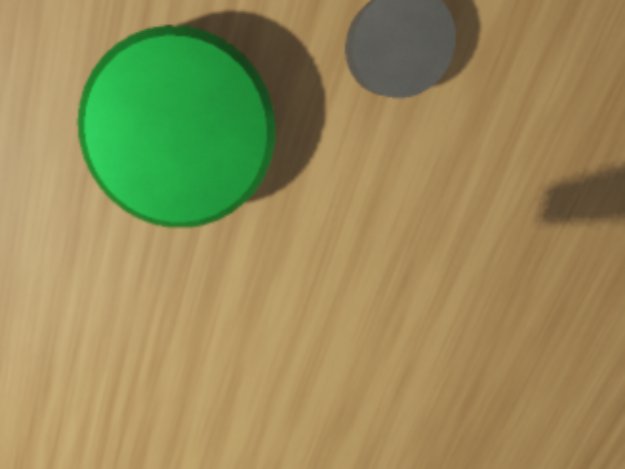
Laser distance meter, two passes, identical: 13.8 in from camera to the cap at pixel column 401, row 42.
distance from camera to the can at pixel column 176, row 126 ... 12.7 in.
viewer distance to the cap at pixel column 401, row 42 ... 13.8 in.
